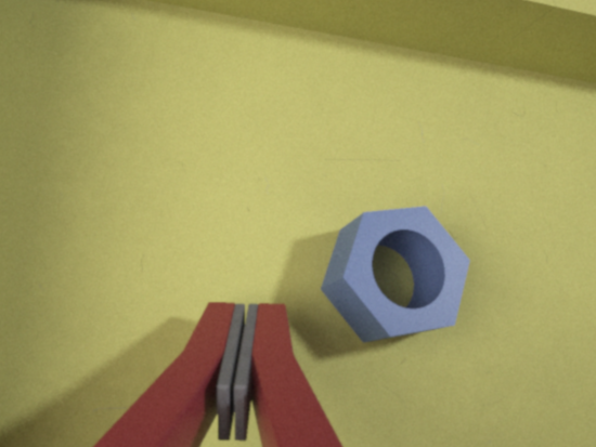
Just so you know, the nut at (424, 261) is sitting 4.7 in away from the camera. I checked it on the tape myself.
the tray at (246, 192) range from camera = 4.7 in.
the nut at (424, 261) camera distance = 4.7 in.
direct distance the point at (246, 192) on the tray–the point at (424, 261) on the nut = 1.5 in.
